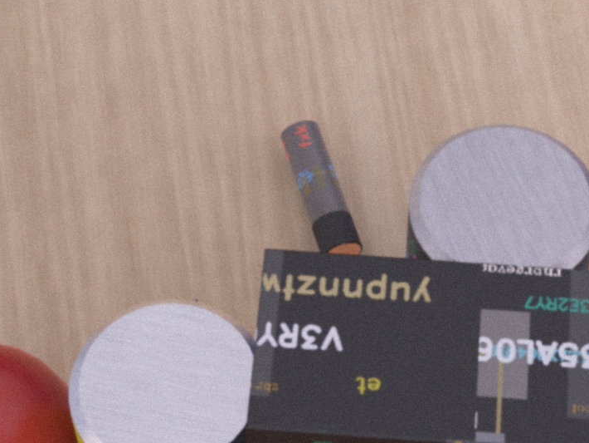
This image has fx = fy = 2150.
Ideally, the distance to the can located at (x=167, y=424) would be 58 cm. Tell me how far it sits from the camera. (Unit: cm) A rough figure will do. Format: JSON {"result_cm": 78}
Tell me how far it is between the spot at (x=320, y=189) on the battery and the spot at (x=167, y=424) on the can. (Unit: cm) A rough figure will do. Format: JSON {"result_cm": 19}
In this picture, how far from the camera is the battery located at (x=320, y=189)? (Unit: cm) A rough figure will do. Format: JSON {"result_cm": 94}
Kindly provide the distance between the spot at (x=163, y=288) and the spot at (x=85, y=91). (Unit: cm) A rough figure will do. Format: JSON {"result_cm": 11}
